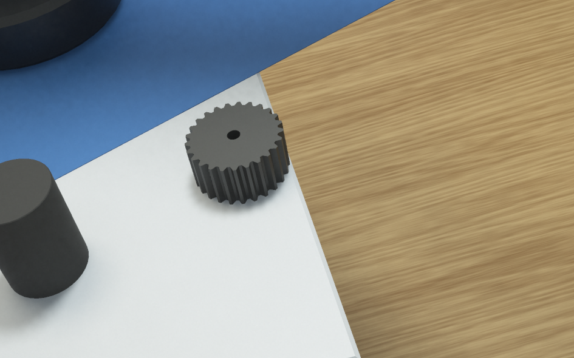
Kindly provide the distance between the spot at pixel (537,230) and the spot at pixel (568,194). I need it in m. 0.08
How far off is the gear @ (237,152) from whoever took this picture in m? 0.36
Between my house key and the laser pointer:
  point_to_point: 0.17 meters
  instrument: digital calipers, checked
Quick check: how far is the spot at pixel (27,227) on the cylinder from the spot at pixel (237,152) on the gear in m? 0.1
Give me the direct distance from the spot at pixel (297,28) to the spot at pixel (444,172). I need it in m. 0.83
